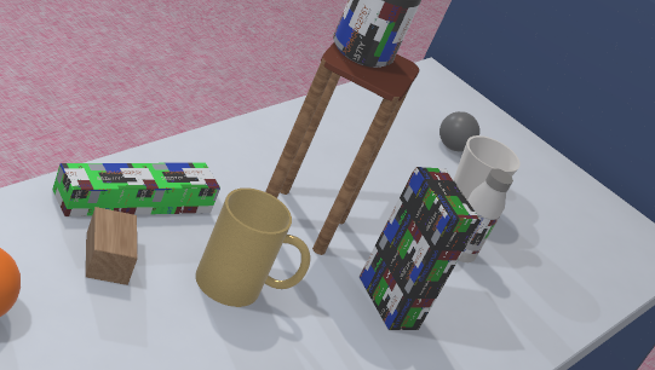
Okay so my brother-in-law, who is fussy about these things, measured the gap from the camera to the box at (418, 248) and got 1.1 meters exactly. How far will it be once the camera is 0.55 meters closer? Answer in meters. 0.55 meters
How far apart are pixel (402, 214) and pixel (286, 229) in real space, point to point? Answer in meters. Roughly 0.13 meters
